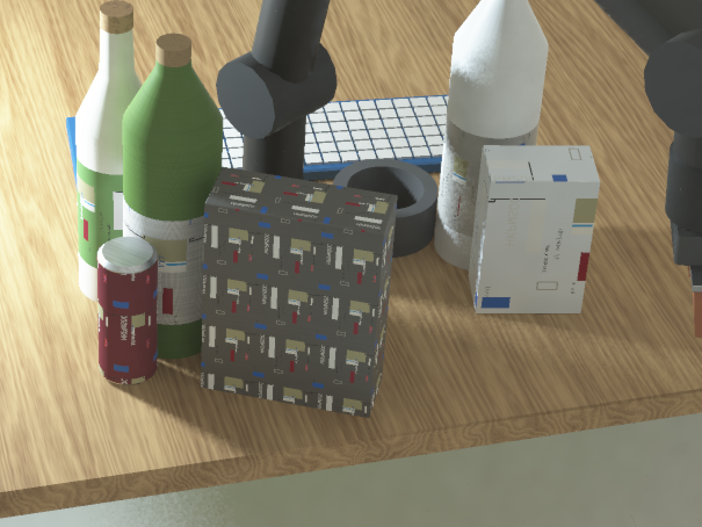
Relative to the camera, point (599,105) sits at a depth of 2.42 meters.
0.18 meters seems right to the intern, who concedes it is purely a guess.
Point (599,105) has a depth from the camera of 2.42 meters.
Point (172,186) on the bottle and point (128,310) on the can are 0.12 meters apart.
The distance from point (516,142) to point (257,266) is 0.32 meters.
